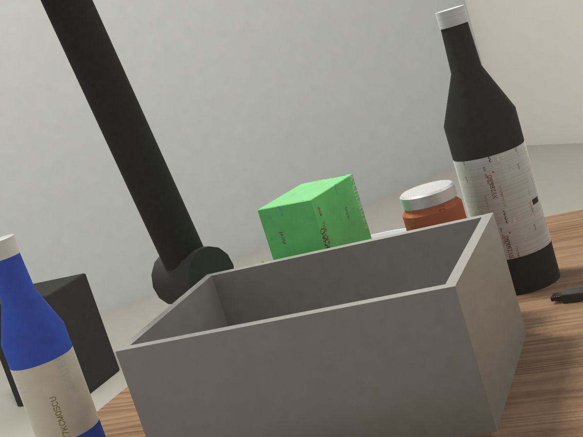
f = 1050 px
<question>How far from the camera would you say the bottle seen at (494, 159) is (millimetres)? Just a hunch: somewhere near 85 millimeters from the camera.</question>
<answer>1061 millimeters</answer>
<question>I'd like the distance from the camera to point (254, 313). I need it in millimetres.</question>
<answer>1057 millimeters</answer>
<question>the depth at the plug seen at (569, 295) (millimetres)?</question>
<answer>1019 millimeters</answer>
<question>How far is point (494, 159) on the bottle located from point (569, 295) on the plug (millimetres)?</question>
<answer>155 millimeters</answer>
